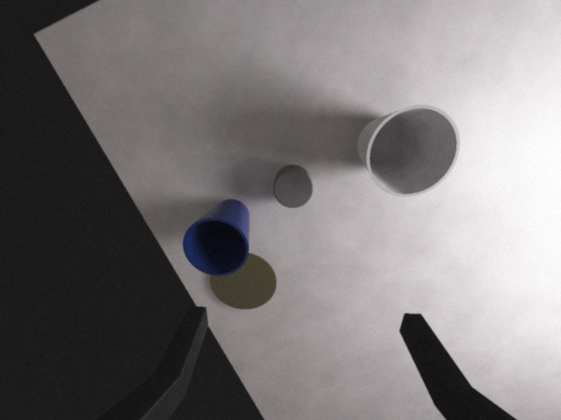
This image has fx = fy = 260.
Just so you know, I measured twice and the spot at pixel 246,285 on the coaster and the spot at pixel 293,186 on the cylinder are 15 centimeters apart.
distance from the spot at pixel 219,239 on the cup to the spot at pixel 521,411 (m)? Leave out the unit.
0.54

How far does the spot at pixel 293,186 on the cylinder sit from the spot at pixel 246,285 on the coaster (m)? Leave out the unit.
0.15

